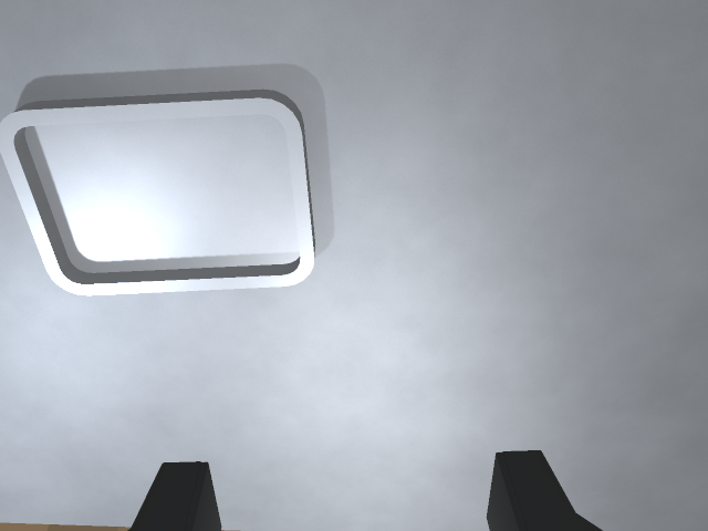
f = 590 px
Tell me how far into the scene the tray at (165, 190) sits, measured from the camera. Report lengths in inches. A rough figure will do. 13 inches
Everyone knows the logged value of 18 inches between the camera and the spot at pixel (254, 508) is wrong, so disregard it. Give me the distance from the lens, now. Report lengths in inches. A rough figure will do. 19 inches
